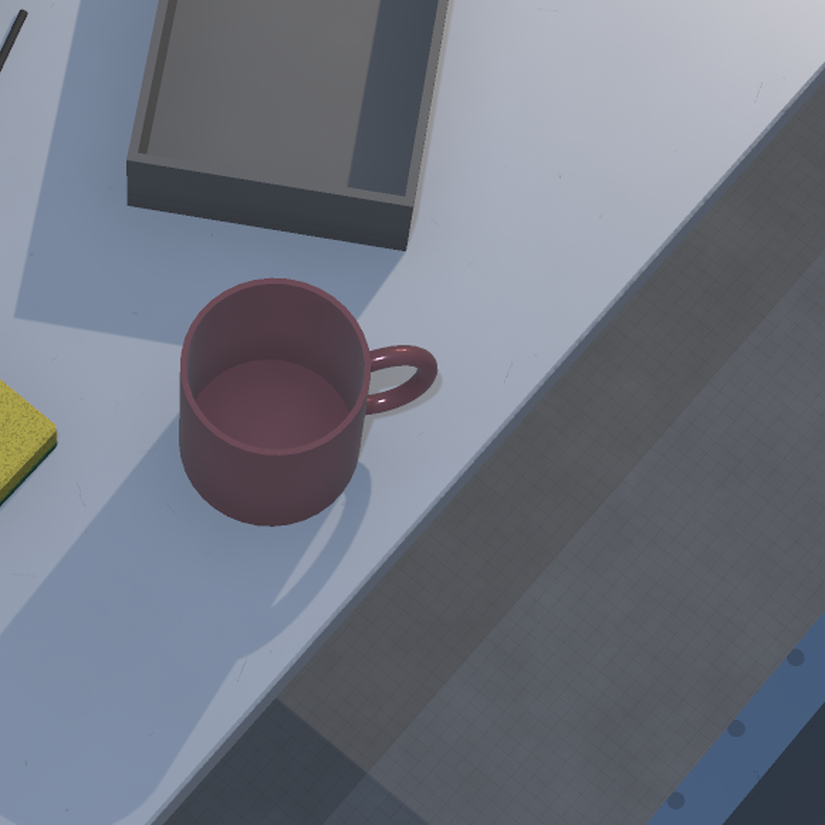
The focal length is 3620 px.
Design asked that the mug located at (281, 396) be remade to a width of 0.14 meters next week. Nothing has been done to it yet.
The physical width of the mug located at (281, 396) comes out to 0.11 meters.
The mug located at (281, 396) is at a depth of 1.81 meters.
